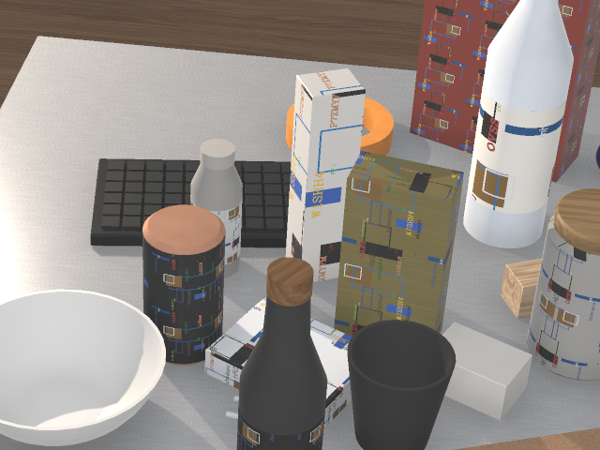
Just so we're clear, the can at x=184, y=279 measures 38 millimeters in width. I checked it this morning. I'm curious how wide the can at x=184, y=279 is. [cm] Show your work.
True size = 3.8 cm (from the question)
No estimate is needed, so the answer is 3.8 cm.
